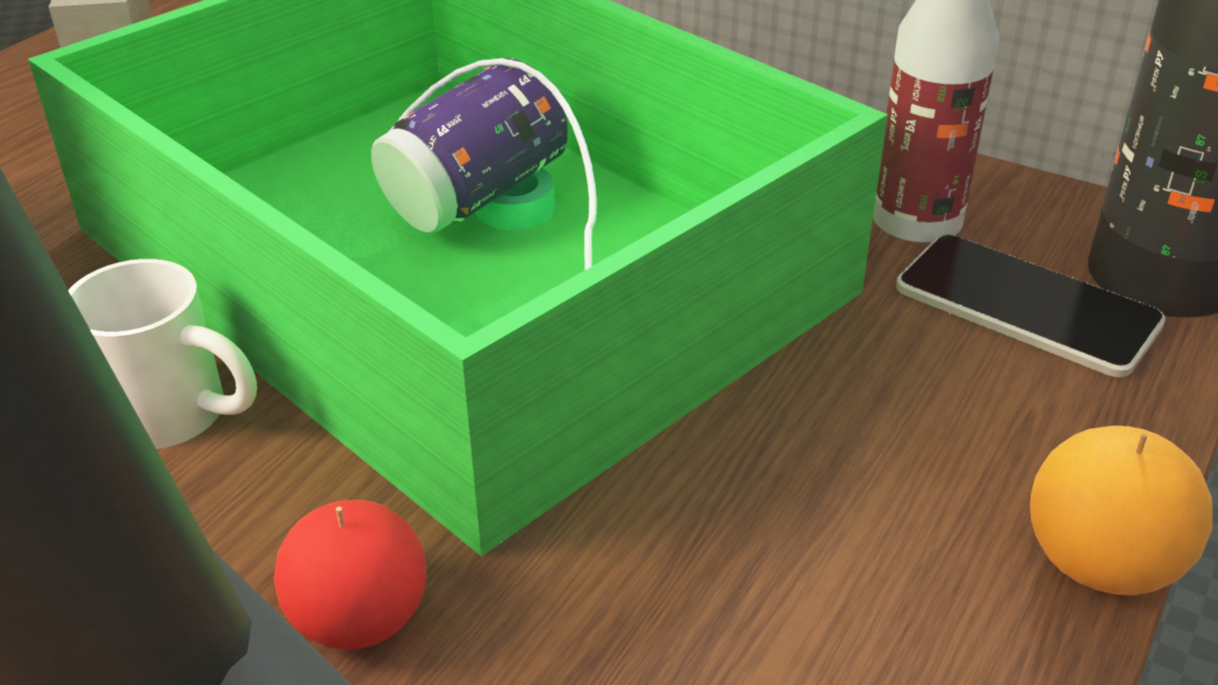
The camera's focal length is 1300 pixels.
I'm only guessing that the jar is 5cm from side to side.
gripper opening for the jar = 6.9cm.
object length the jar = 12cm.
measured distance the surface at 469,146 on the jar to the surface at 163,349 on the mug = 22.1cm.
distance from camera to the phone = 75.6cm.
